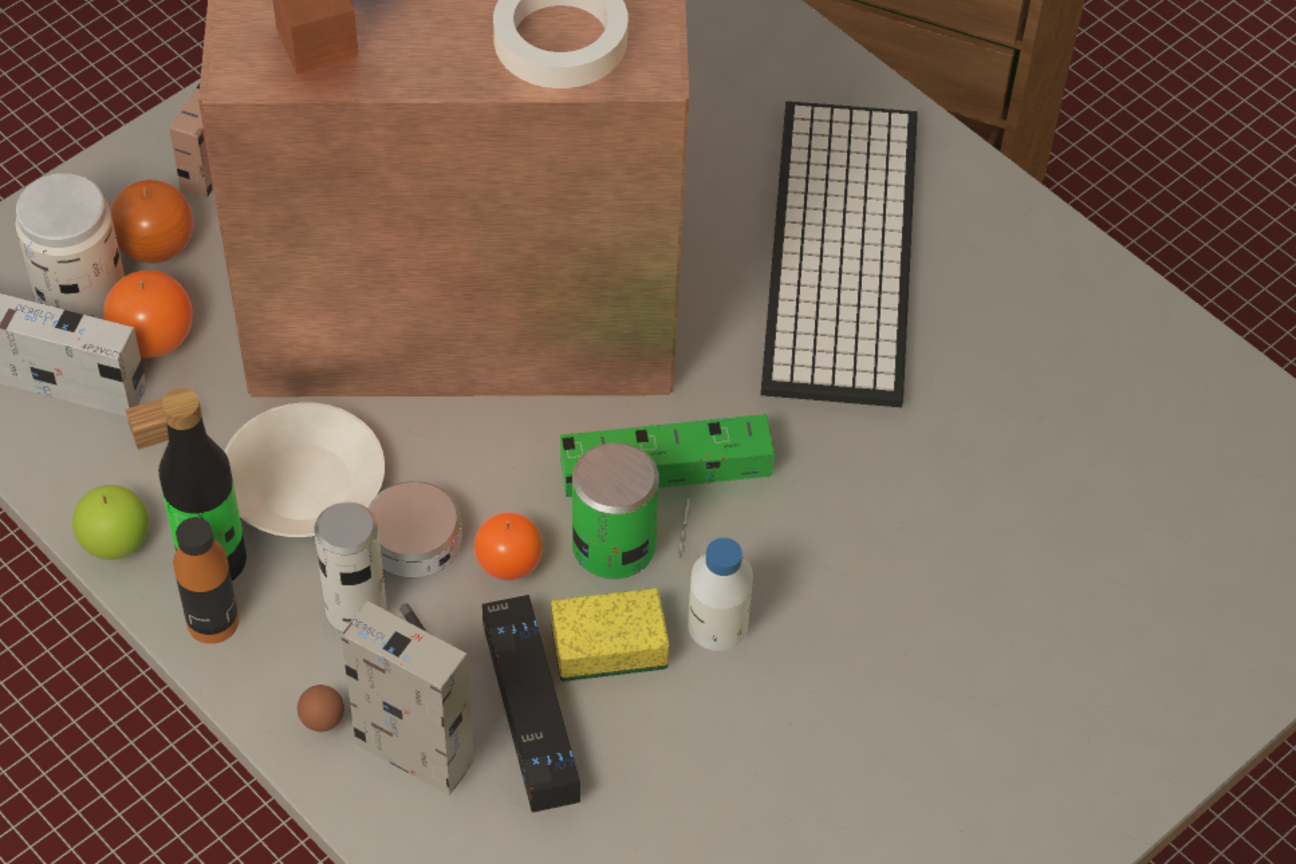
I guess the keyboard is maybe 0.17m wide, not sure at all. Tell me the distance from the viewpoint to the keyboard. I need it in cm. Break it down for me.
True span ≈ 12.8 cm
Edge pixels: (774, 248), (909, 259)
Span in the image = sqrt((909 - 774)^2 + (259 - 248)^2) = 135 px
Focal length ≈ 2650 px
Depth = focal length * true span / span in the image = 2650 * 12.8 / 135 = 251.3 cm
